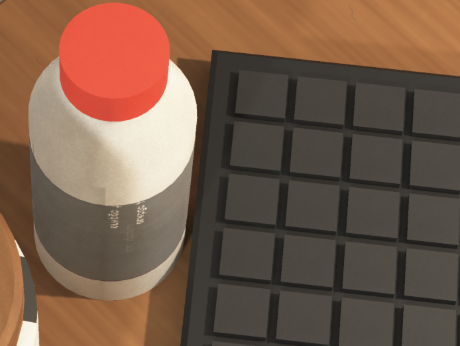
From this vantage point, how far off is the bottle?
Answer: 21.8 inches.
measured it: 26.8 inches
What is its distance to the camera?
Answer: 26.8 inches.
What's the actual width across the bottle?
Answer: 2.3 inches.
